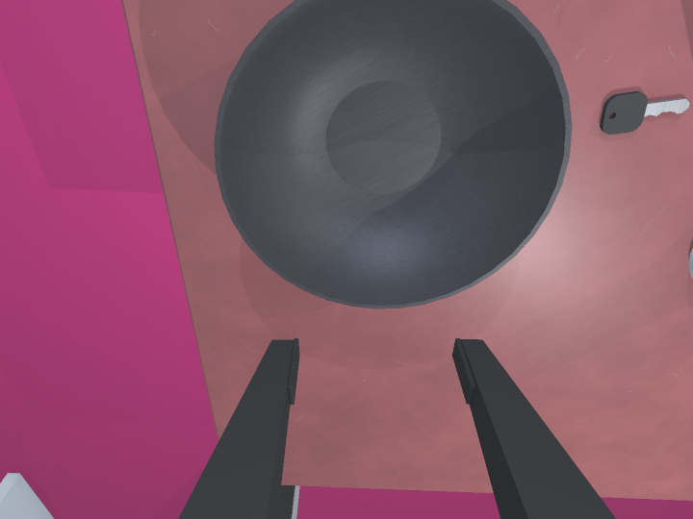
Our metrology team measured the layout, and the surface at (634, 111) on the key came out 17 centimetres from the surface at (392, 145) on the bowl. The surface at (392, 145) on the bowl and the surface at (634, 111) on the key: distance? 17 centimetres
